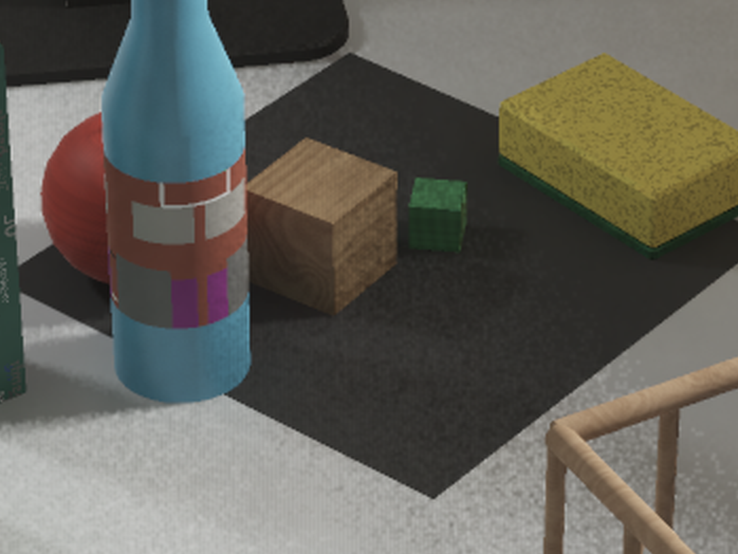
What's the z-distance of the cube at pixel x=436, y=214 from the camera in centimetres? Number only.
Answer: 179
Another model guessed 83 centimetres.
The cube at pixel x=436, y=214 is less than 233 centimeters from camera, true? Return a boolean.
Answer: true
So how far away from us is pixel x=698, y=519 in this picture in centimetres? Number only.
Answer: 164
